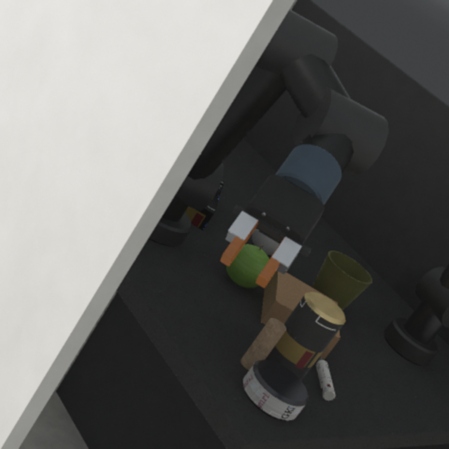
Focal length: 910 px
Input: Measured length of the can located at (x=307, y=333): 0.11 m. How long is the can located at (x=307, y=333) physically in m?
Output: 0.11
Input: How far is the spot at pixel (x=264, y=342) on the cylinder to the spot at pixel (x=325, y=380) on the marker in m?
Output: 0.14
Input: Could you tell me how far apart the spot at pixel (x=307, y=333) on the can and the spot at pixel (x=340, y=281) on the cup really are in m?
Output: 0.31
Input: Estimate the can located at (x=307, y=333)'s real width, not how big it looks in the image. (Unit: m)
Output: 0.06
